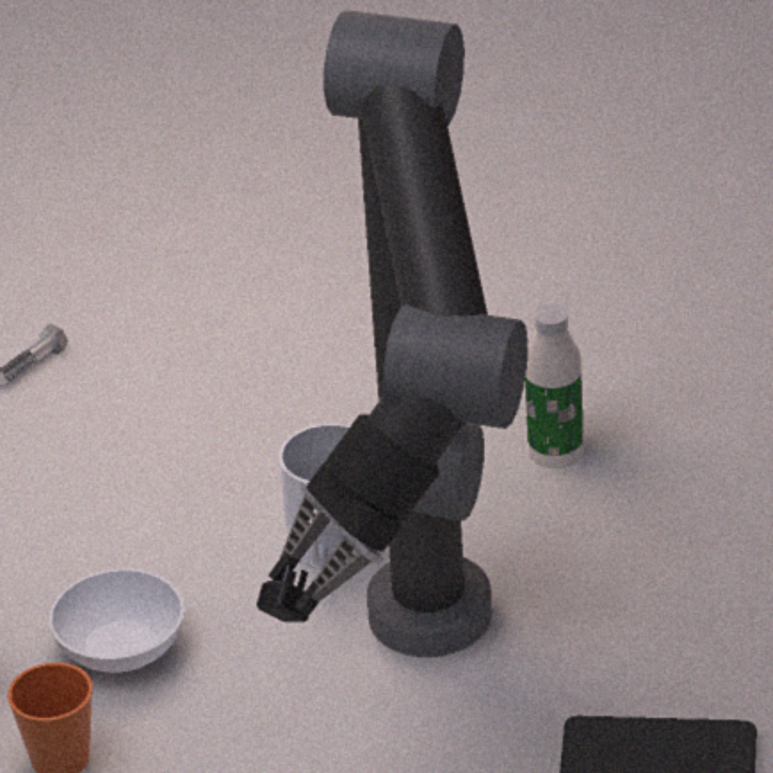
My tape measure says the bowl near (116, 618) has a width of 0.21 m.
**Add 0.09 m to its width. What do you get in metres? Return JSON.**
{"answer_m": 0.3}

